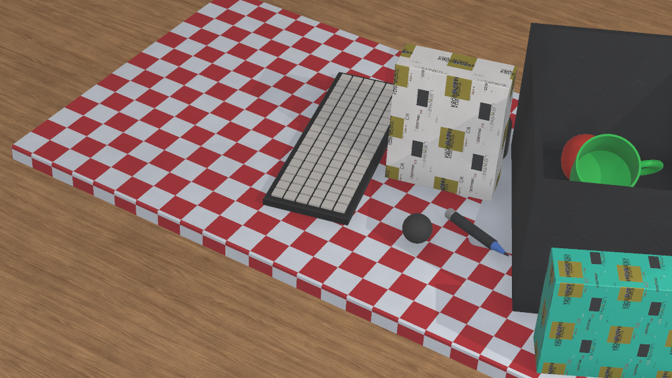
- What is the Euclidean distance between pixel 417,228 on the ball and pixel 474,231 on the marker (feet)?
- Around 0.3 ft, point to point.
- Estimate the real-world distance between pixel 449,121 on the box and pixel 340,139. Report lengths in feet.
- They're about 0.7 ft apart.
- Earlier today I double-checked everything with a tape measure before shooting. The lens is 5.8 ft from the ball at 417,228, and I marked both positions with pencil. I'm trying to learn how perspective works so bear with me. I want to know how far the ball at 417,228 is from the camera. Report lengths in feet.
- You said it's 5.8 ft.
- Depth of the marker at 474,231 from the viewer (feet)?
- 5.9 ft from the camera.
